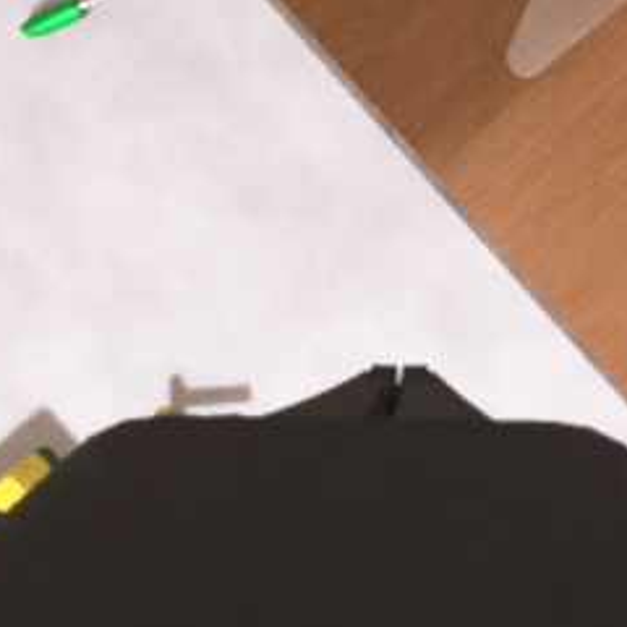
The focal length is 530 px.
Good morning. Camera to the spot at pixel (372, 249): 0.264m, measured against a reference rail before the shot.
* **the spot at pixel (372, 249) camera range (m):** 0.264
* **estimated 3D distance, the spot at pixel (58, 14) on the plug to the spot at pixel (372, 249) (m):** 0.178
